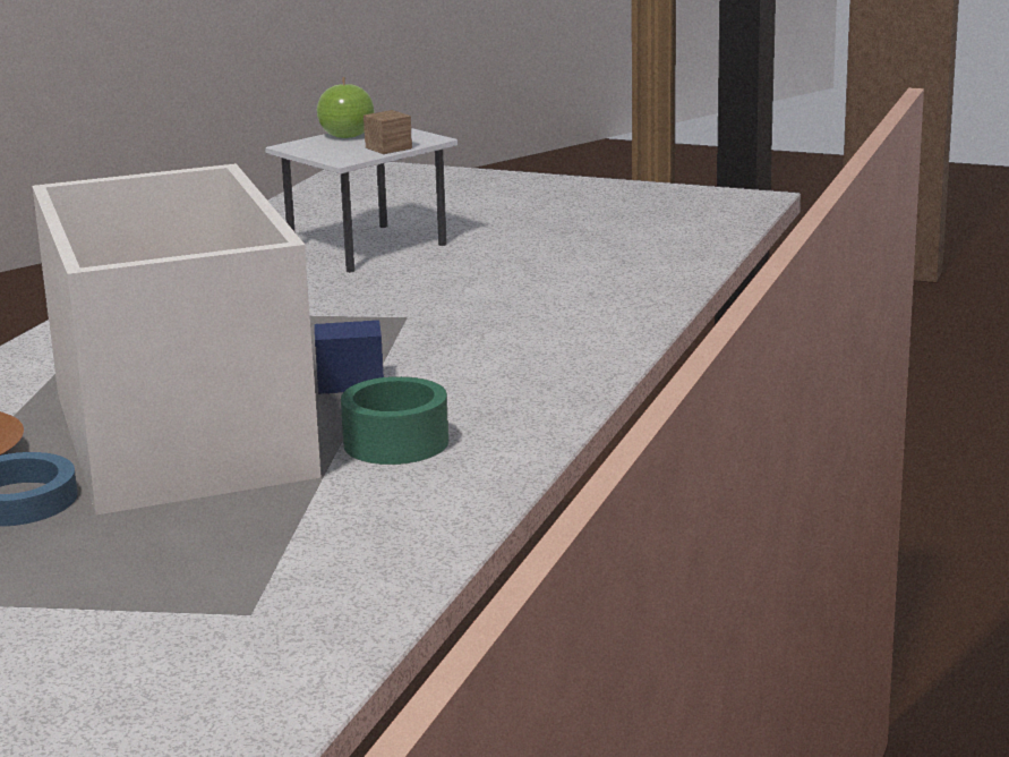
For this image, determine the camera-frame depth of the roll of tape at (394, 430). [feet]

Roughly 5.4 feet

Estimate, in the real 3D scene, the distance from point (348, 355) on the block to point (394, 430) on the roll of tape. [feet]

Roughly 0.6 feet

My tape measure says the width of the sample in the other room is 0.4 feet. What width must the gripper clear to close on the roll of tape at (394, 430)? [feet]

Roughly 0.3 feet

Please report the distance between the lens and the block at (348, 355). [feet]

Roughly 5.9 feet

